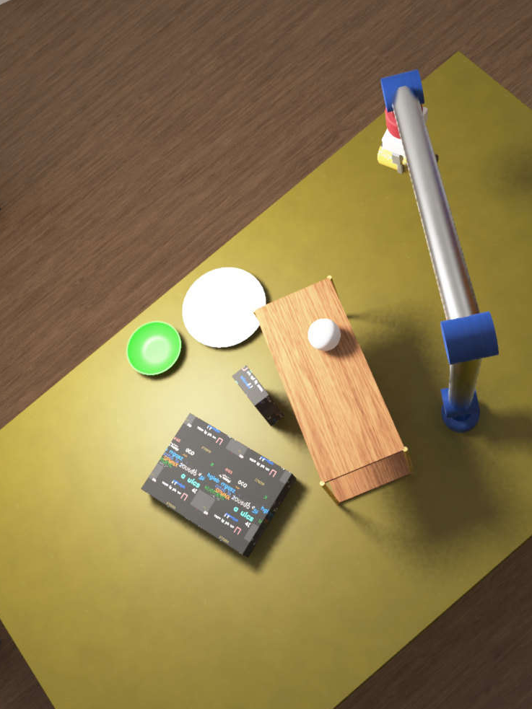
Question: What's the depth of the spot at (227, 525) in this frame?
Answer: 1.98 meters

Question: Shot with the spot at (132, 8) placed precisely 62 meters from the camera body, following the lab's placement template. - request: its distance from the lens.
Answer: That 62 meters doesn't fit this picture. I'd estimate 3.74 meters.

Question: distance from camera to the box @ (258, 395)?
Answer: 1.94 meters

